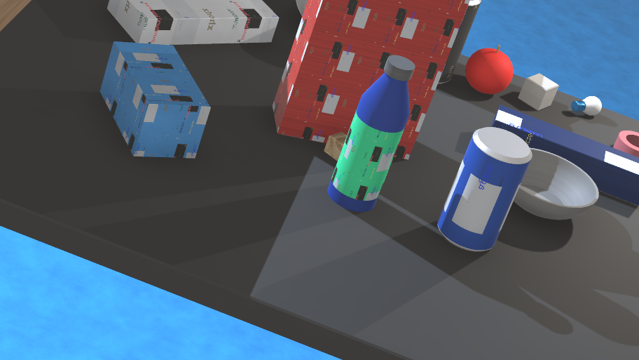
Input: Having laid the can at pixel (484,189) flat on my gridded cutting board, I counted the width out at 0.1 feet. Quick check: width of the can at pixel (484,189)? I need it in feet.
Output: 0.1 feet.
